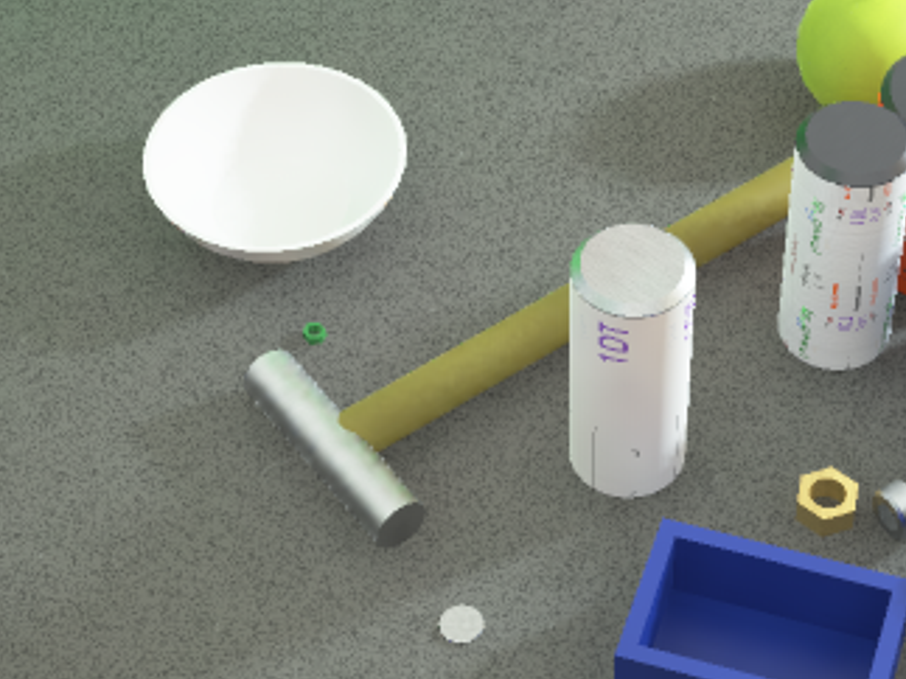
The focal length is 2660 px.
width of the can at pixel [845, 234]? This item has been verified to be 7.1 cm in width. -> 7.1 cm wide.
